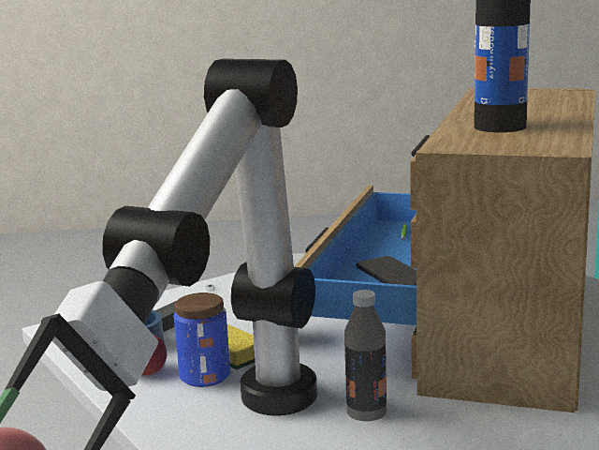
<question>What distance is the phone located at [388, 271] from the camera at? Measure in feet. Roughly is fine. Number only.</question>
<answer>5</answer>
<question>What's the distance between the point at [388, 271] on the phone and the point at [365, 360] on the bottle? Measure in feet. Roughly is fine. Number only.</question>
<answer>1</answer>
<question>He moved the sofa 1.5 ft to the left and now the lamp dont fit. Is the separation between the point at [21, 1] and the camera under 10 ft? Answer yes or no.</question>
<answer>No.</answer>
